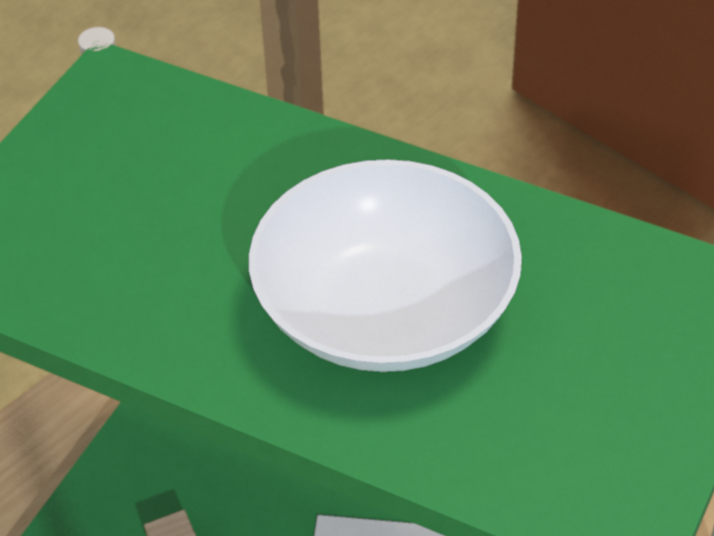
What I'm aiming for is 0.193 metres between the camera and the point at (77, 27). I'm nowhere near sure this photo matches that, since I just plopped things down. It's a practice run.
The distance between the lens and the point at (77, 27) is 2.478 metres.
